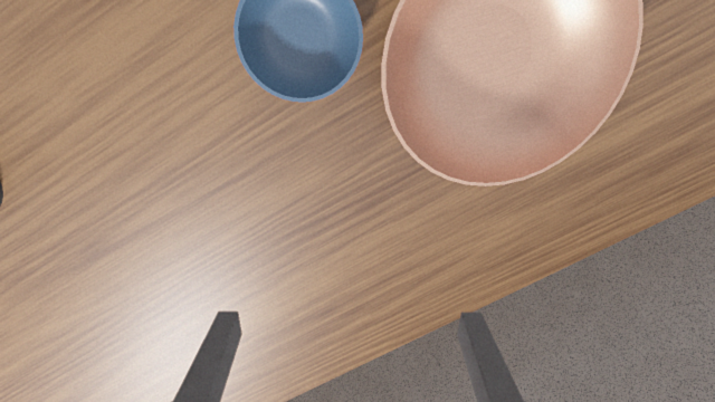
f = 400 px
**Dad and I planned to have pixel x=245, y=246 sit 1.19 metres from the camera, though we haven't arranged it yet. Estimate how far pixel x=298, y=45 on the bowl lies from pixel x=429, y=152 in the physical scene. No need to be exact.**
roughly 0.14 metres

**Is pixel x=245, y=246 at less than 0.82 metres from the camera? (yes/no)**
yes

